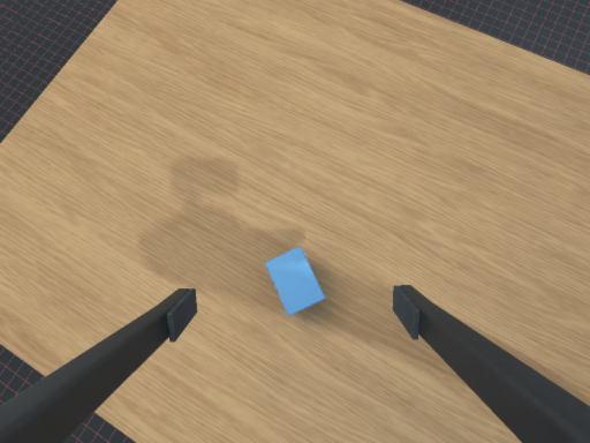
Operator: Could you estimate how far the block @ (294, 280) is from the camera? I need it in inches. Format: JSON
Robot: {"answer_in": 9.7}
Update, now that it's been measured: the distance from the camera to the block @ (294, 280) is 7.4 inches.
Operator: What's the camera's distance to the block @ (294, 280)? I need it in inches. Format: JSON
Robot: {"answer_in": 7.4}
